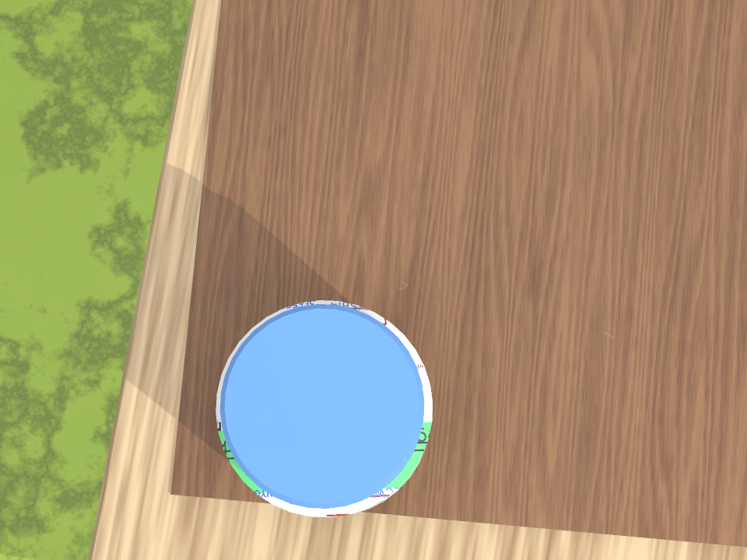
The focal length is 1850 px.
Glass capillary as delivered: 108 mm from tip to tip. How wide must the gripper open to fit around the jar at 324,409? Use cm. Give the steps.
Depth ≈ 73.9 cm
Edge pixels: (216, 408), (432, 408)
Size in pixels = 432 − 216 = 216 px
Real size = depth × size in pixels / focal length = 73.9 × 216 / 1850 = 8.6 cm
